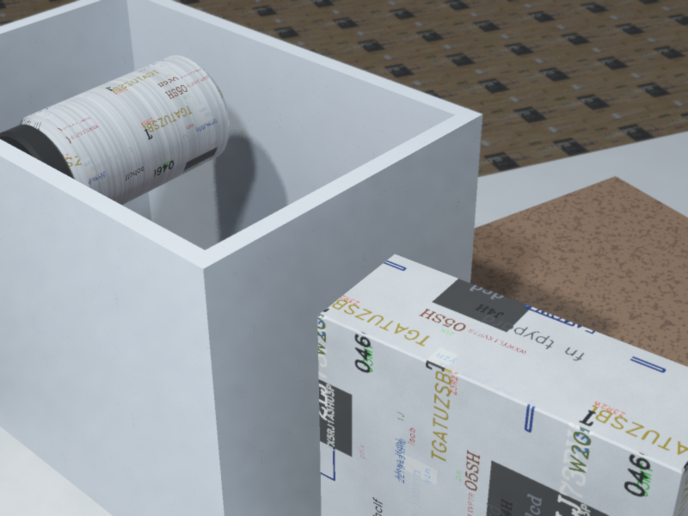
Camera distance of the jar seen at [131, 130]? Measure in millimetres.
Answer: around 628 millimetres
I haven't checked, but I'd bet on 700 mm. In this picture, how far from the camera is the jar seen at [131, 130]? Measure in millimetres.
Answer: around 628 millimetres
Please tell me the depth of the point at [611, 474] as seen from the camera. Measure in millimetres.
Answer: around 422 millimetres
